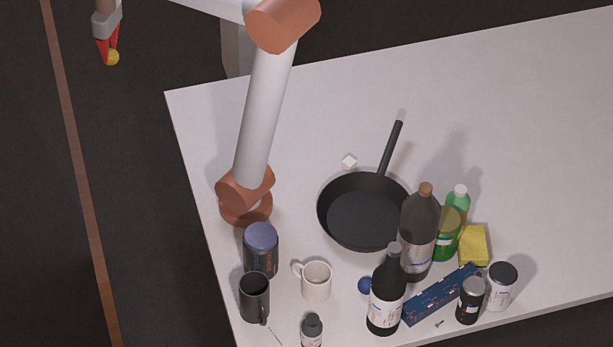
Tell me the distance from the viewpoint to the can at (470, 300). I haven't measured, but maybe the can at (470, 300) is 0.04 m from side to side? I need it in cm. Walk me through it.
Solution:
True span: about 5.0 cm
Opposite edges: (459, 297), (481, 303)
Span in pixels = sqrt((481 - 459)^2 + (303 - 297)^2) = 23 px
Focal length: about 1040 px
Depth = focal length * true span / span in pixels = 1040 * 5.0 / 23 = 226.1 cm
